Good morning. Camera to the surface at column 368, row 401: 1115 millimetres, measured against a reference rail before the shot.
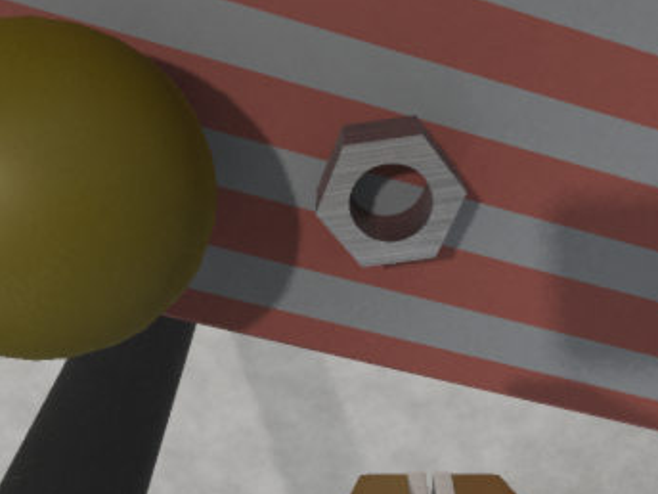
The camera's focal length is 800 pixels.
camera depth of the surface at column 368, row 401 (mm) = 1115
